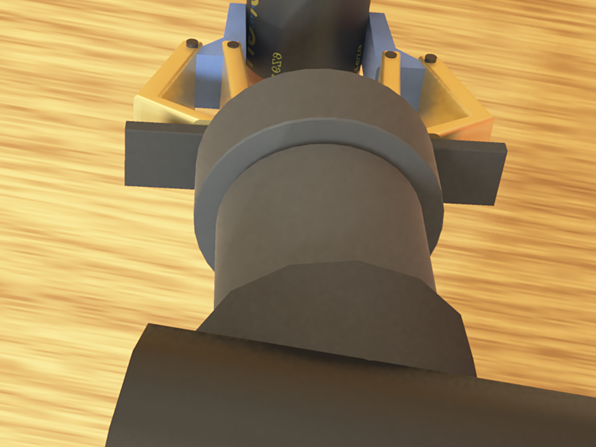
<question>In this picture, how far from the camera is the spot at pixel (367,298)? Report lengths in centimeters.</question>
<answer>30.7 centimeters</answer>
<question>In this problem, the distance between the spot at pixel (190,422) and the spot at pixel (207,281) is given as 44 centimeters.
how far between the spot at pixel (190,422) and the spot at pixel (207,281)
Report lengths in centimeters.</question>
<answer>44 centimeters</answer>
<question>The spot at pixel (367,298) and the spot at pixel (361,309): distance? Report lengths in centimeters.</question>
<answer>0.5 centimeters</answer>
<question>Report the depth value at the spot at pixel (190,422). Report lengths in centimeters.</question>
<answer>27.5 centimeters</answer>
